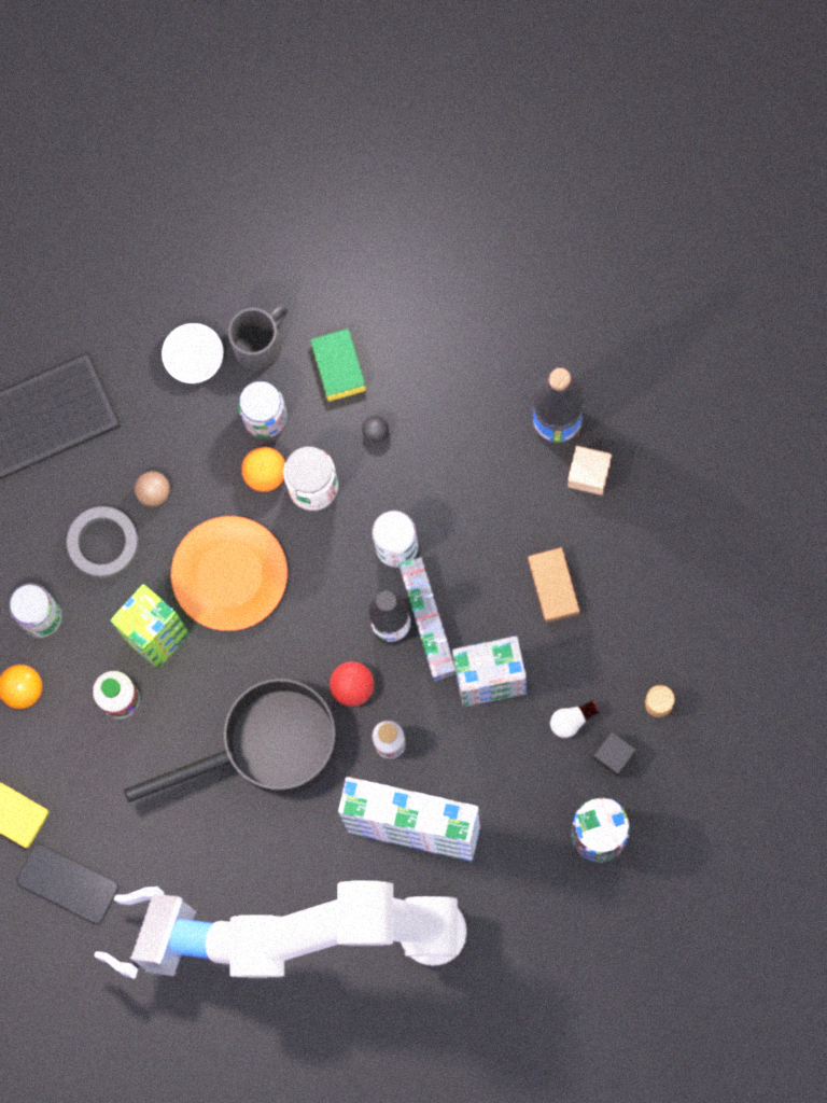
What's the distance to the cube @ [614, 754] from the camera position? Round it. about 4.8 m
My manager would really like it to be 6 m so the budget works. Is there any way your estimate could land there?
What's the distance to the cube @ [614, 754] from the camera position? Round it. about 4.8 m
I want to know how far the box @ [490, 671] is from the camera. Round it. about 4.7 m
